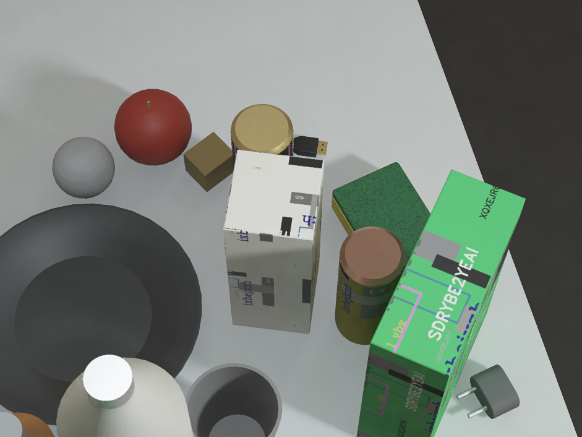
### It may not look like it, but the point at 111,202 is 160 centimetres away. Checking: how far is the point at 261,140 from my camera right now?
It's 143.6 centimetres away.

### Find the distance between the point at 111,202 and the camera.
I'll go with the given 160 centimetres.

